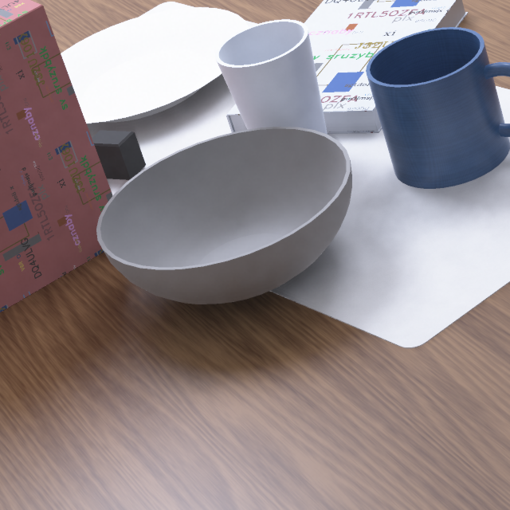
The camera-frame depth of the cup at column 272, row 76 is 154 centimeters.
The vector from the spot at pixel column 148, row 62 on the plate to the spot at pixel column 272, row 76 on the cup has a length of 34 centimeters.
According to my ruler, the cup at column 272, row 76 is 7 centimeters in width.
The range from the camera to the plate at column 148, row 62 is 200 centimeters.
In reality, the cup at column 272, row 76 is 7 centimeters wide.
